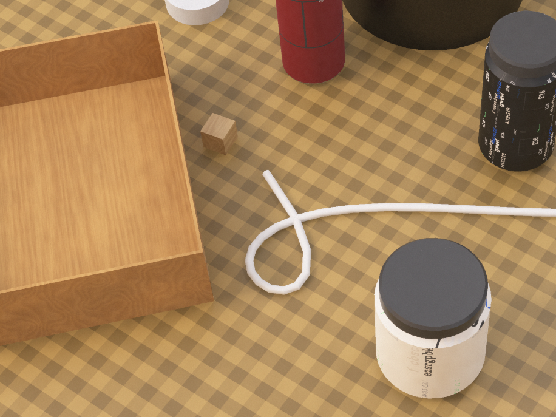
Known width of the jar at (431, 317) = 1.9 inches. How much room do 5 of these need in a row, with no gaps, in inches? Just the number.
9.5
